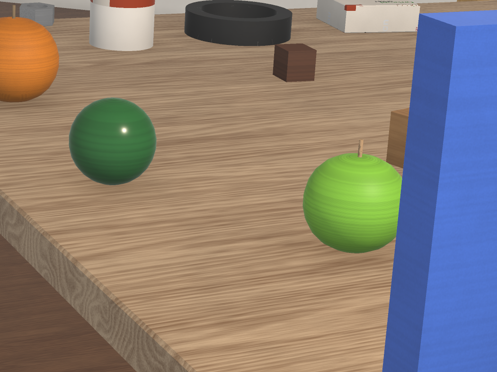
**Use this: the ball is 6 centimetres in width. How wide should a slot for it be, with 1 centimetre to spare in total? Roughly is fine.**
7 centimetres.

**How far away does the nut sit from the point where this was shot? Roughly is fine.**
148 centimetres.

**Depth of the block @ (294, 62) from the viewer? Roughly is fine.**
131 centimetres.

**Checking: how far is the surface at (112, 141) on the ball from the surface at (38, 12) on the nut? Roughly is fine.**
56 centimetres.

